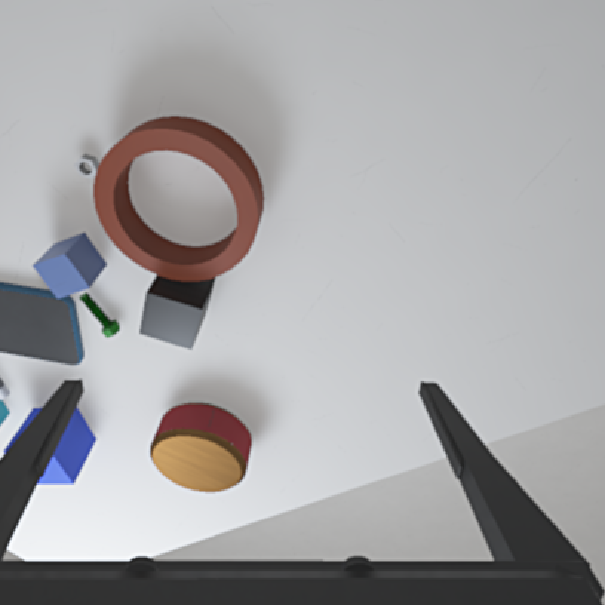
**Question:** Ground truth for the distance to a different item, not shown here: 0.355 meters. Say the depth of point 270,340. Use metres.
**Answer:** 0.367 meters.

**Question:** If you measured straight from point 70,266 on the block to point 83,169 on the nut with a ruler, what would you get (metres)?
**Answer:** 0.063 meters.

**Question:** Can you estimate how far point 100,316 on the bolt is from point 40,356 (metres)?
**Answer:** 0.082 meters.

